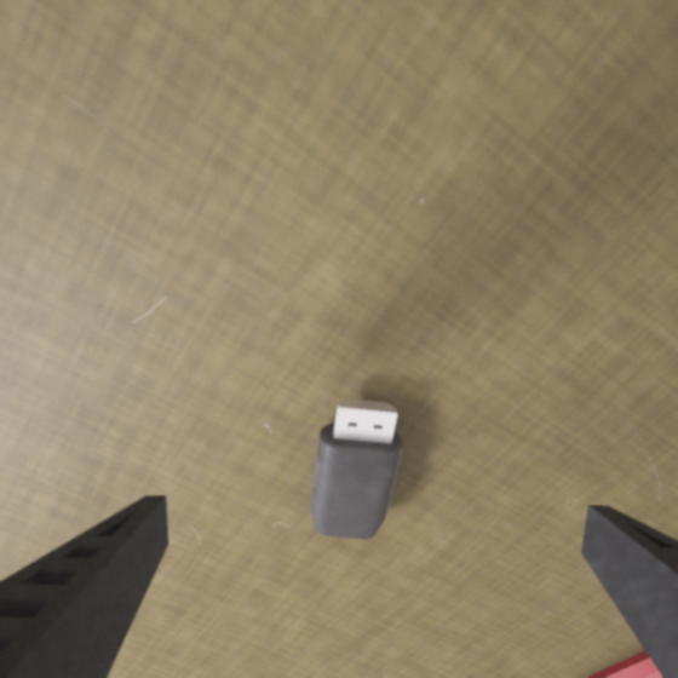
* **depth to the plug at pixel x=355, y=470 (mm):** 113
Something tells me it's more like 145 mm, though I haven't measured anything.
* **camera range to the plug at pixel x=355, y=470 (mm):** 113
